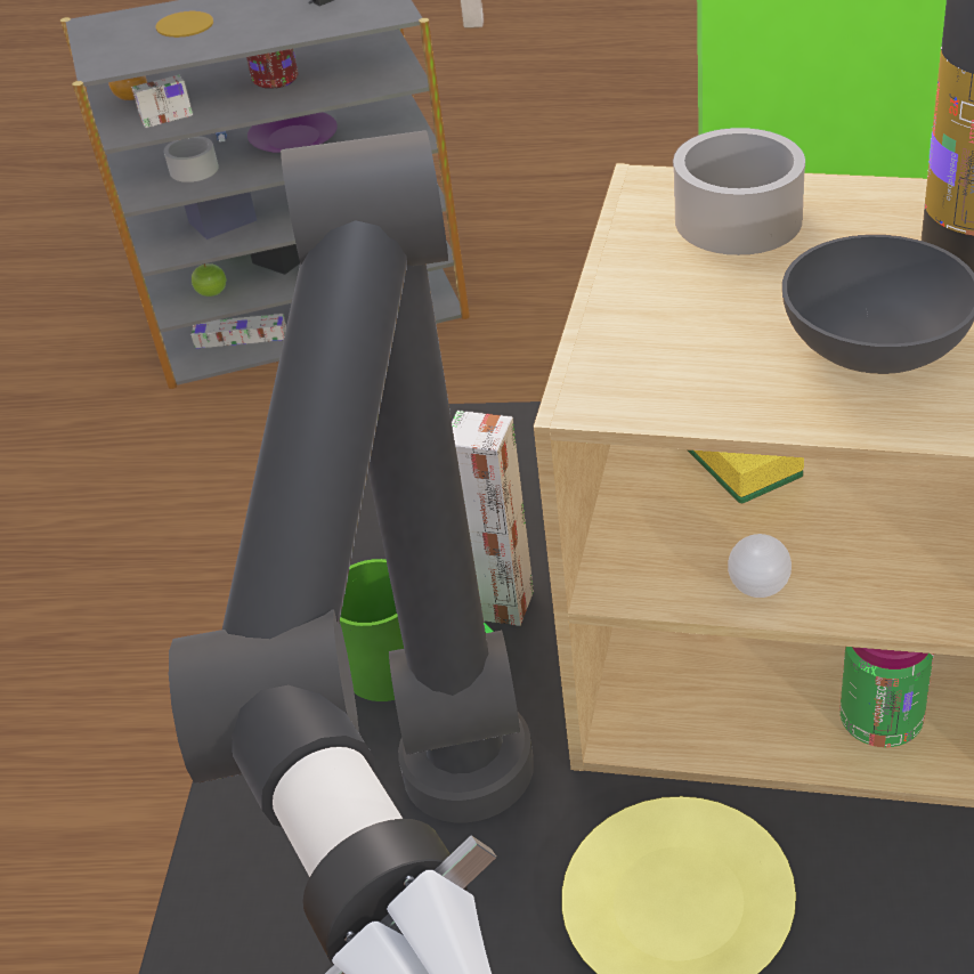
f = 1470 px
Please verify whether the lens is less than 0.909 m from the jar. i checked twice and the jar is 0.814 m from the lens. yes
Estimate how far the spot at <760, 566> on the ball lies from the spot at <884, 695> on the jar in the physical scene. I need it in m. The spot at <884, 695> on the jar and the spot at <760, 566> on the ball are 0.124 m apart.
